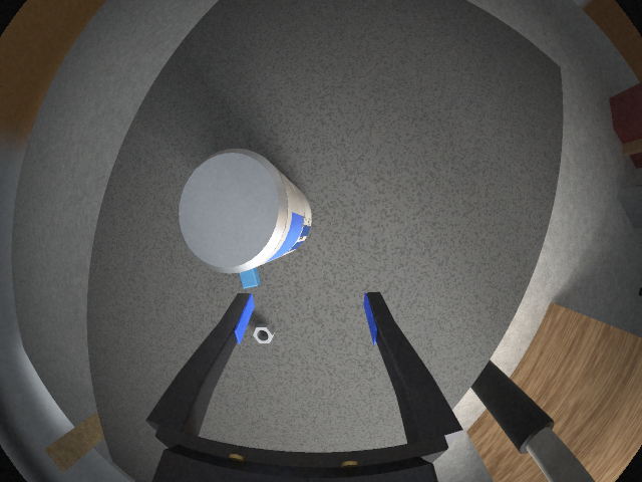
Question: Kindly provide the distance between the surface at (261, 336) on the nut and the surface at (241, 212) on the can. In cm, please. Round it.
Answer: 17 cm

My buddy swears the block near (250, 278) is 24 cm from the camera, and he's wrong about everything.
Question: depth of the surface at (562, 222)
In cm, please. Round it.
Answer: 79 cm

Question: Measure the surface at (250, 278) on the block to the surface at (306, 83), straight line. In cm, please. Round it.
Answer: 22 cm

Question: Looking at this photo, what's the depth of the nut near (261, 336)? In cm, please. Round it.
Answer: 24 cm

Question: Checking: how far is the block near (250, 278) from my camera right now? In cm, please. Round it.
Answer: 23 cm

